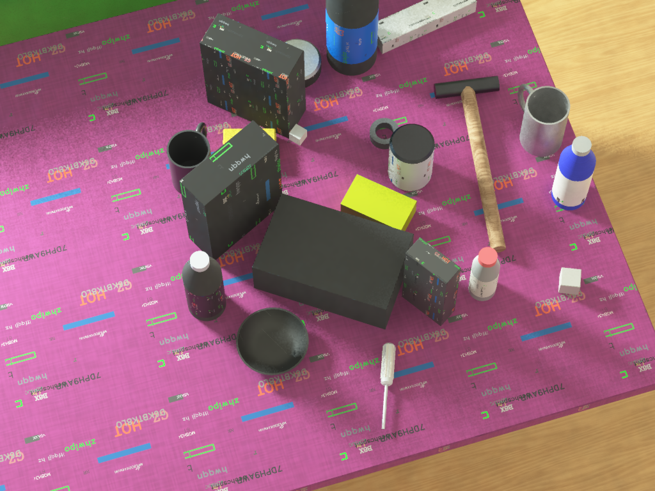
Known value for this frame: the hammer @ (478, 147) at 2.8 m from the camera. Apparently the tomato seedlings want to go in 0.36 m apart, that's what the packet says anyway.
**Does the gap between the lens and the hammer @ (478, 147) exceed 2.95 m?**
no

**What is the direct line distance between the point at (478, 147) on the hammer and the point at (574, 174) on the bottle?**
0.19 m

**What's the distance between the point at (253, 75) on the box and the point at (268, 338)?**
0.39 m

